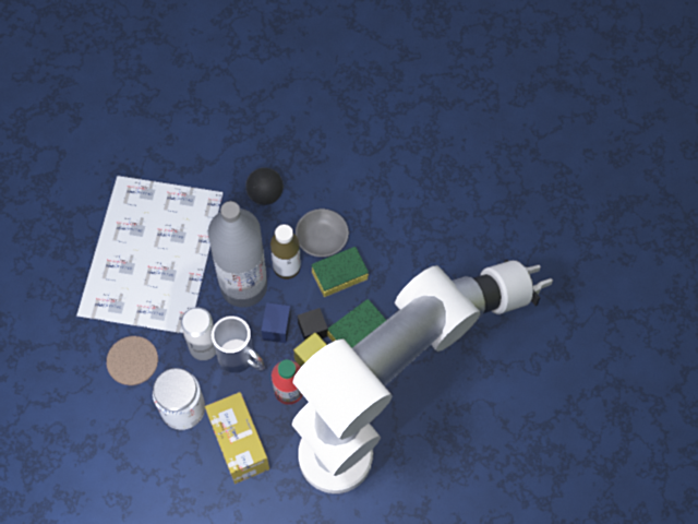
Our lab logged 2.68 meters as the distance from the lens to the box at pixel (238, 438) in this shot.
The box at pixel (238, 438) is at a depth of 2.68 meters.
